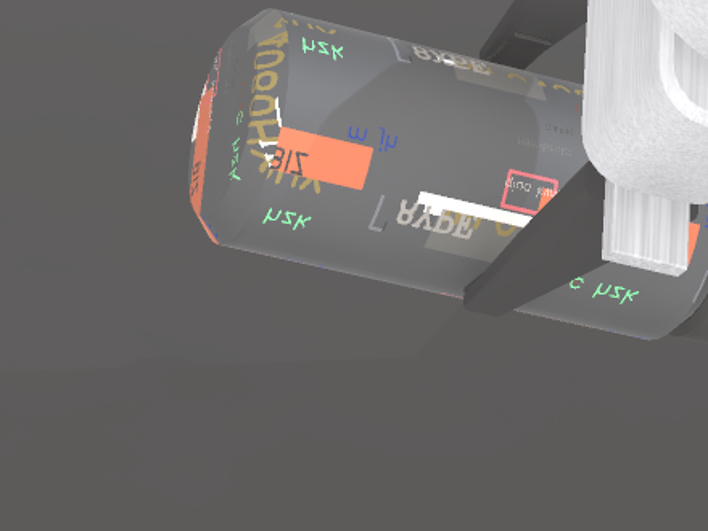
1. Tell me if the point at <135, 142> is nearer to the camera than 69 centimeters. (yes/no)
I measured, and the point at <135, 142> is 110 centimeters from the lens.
no
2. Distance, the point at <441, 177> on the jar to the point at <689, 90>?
11 centimeters
